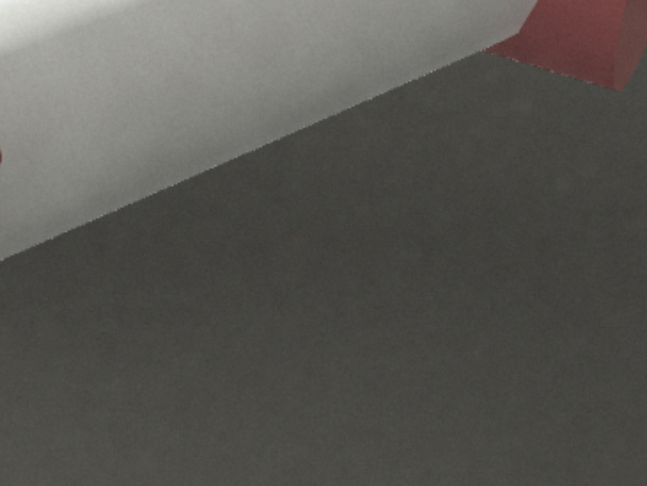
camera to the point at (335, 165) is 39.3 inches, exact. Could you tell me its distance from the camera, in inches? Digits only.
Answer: 39.3
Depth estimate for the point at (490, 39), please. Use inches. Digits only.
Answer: 25.4
